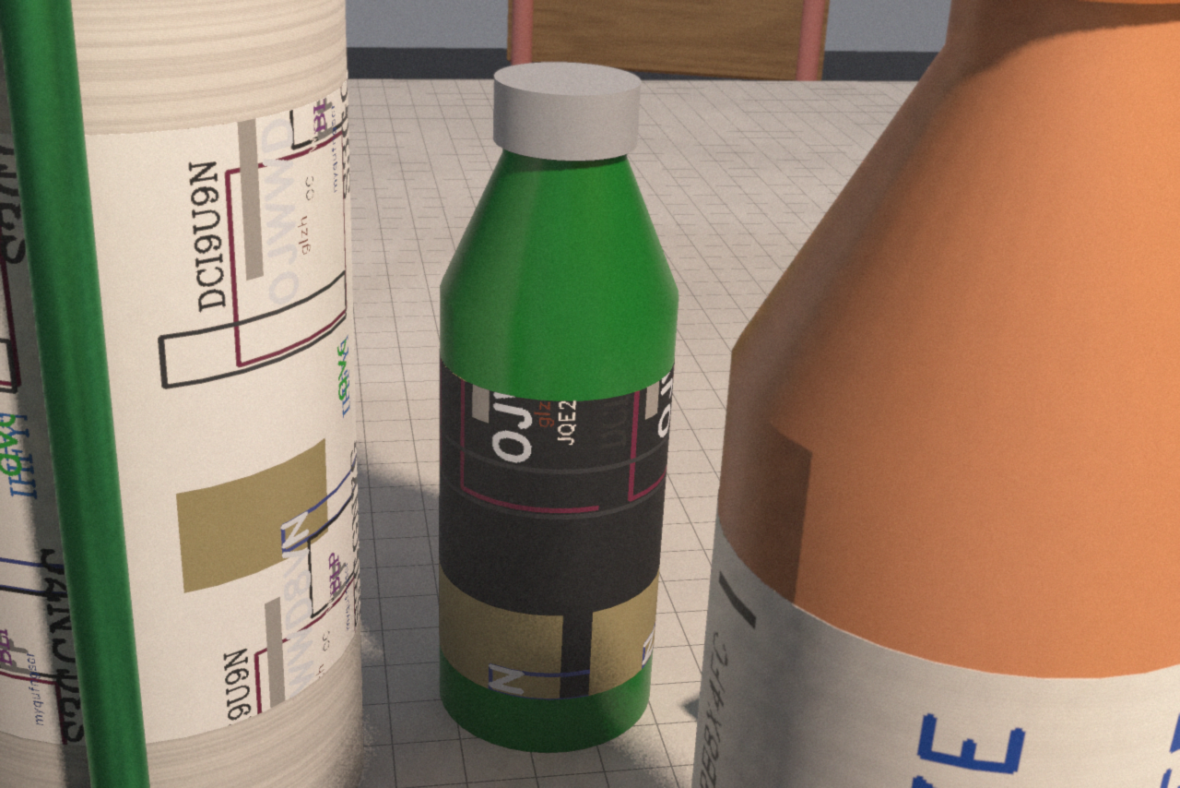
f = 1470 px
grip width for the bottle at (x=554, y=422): 5 cm
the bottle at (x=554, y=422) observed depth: 30.4 cm
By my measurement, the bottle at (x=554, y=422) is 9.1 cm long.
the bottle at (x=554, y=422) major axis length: 9.1 cm
